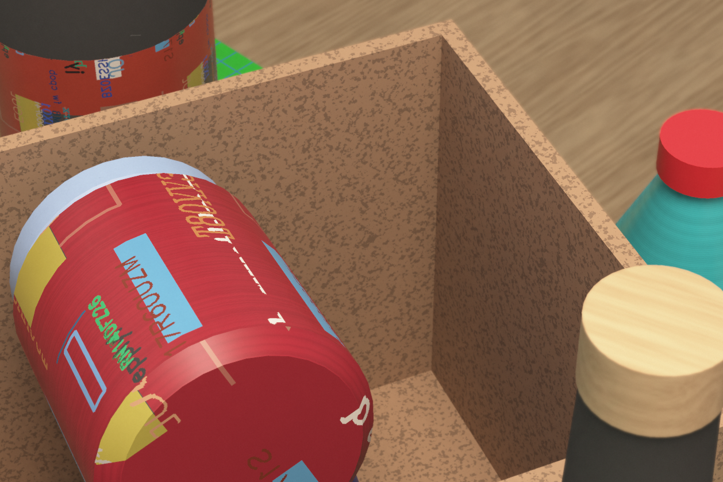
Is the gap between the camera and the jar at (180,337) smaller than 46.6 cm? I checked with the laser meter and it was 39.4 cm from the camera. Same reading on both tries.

Yes

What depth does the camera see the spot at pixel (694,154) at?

46.1 cm

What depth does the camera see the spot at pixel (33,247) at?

44.4 cm

